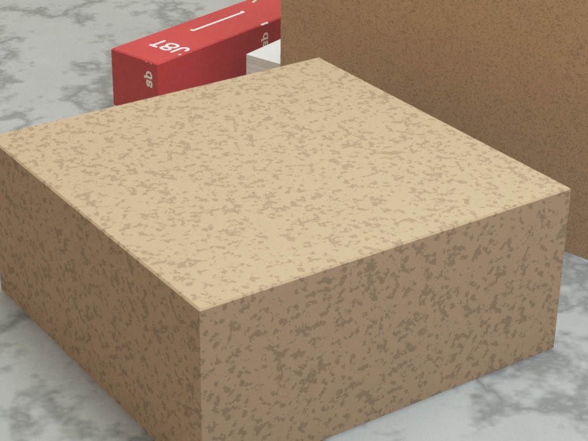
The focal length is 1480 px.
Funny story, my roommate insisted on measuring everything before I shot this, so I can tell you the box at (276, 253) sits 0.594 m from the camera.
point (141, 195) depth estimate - 0.639 m.
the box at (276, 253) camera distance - 0.594 m.
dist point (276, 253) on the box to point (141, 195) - 0.078 m.
